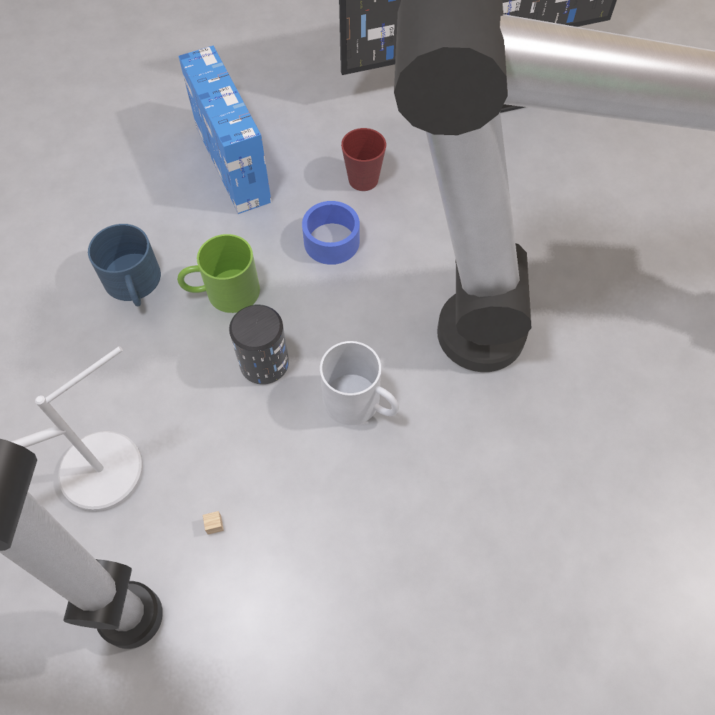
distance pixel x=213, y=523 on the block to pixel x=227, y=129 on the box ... 0.585 meters.
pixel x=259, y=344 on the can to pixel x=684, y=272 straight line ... 0.694 meters.
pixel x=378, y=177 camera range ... 1.278 meters.
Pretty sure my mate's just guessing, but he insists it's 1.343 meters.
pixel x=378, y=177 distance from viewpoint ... 1.278 meters.
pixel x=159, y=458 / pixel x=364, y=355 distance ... 0.322 meters.
